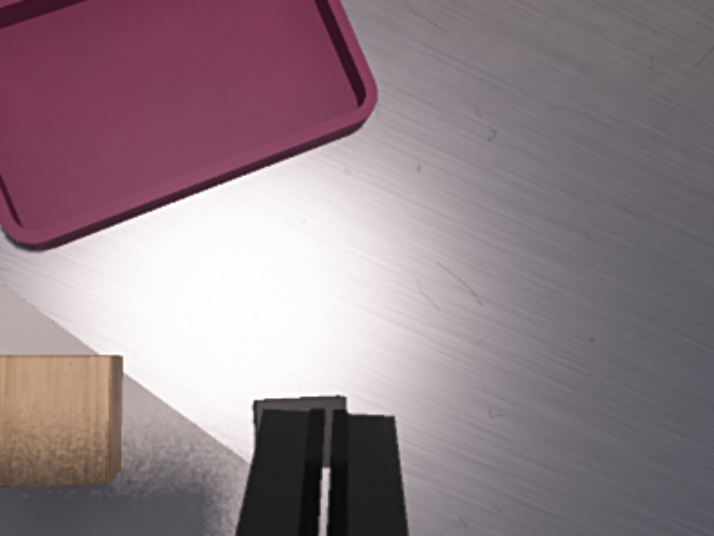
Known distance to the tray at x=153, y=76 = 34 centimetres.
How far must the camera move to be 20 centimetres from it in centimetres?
14 centimetres
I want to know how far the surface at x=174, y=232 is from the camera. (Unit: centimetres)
34 centimetres
